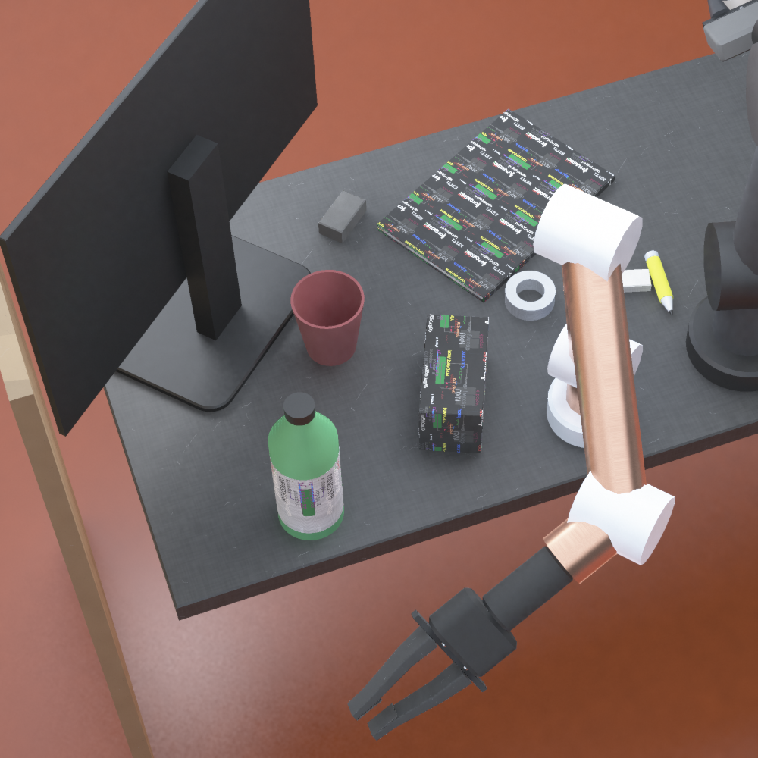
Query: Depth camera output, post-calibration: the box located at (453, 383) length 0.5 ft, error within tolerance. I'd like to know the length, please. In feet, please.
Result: 0.5 ft
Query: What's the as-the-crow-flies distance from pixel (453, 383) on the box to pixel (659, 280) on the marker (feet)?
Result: 1 ft
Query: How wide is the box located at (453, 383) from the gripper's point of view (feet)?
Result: 0.2 ft
